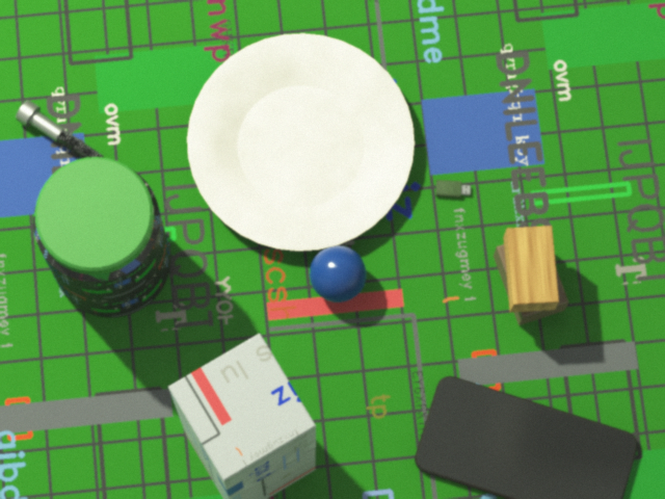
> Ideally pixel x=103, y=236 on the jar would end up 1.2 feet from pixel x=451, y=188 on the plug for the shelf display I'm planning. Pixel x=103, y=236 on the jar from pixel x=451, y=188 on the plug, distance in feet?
1 foot
